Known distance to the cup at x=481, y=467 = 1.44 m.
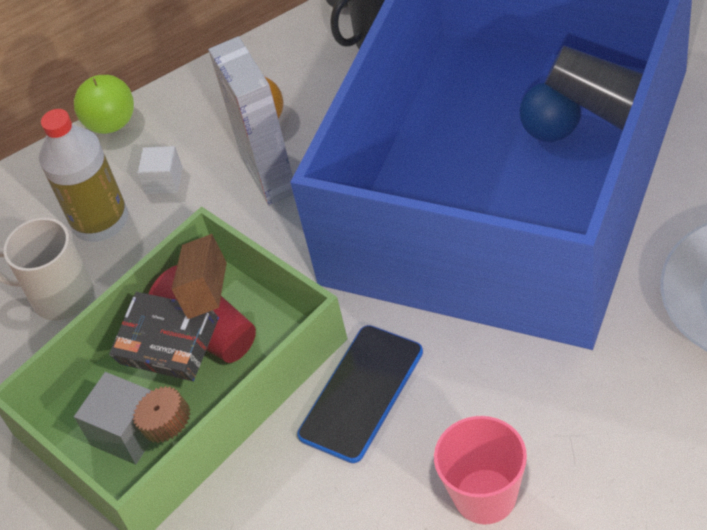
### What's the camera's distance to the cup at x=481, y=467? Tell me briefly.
1.44 m, going by the figure you gave.

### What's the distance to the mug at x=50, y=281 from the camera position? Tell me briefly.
Depth: 1.59 m.

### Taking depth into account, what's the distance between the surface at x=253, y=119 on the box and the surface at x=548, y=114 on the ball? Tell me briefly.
0.36 m

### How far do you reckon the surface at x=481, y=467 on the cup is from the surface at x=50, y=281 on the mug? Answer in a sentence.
I get 0.56 m.

